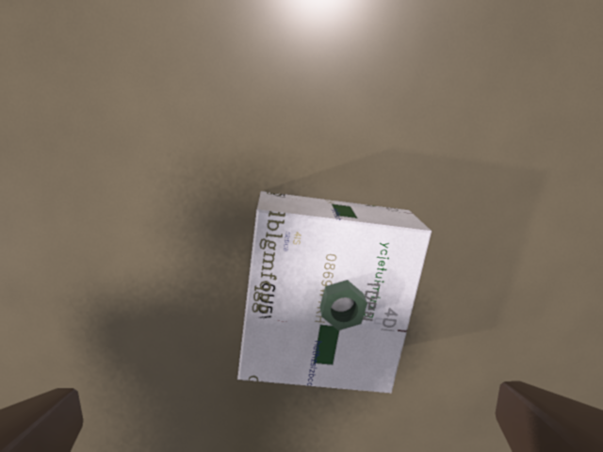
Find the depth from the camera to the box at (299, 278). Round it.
About 16 centimeters.
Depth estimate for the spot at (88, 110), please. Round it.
About 17 centimeters.
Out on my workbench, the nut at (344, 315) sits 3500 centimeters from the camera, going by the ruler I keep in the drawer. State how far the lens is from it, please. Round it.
3500 centimeters can't be right. It looks like about 17 centimeters.
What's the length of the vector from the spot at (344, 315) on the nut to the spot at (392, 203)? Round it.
About 6 centimeters.
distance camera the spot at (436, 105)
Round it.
About 18 centimeters.
